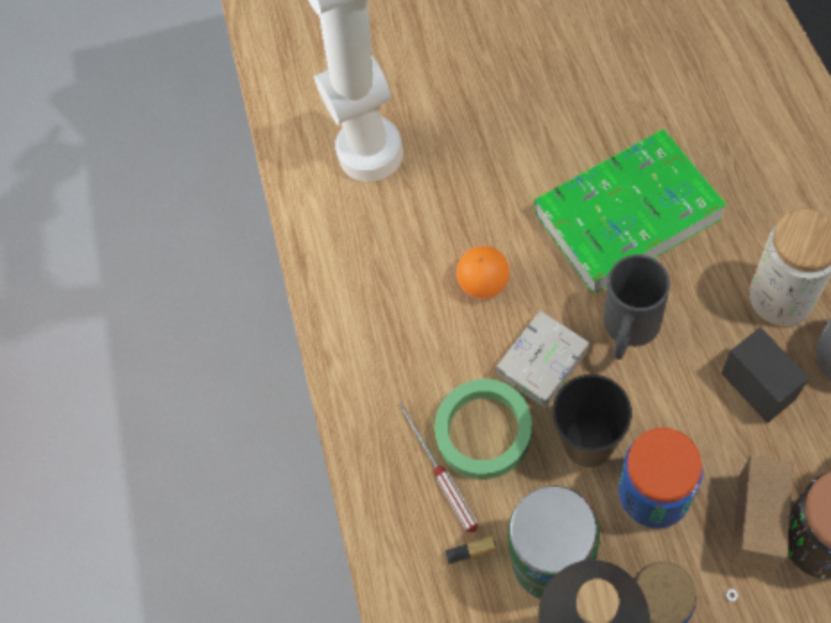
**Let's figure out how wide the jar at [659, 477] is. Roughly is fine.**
roughly 8 centimeters

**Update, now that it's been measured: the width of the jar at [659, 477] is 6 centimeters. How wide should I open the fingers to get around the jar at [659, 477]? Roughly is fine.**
6 centimeters

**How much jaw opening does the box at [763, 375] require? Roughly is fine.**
roughly 6 centimeters

